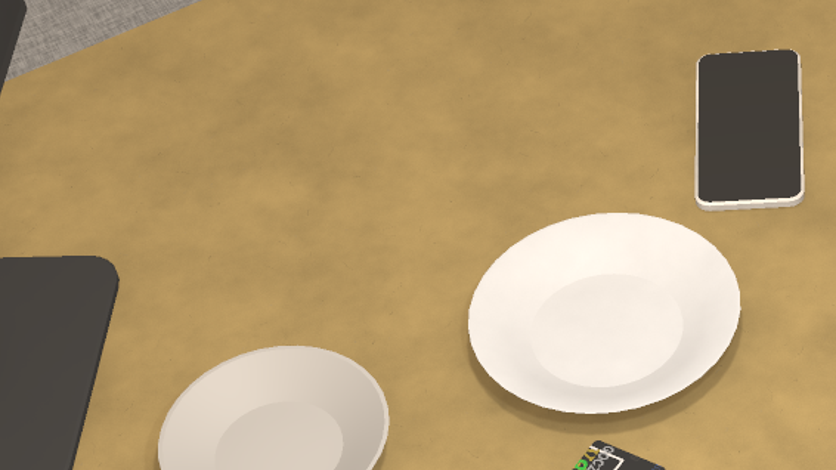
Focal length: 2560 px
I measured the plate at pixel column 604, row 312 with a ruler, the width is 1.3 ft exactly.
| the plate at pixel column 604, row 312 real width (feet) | 1.3 |
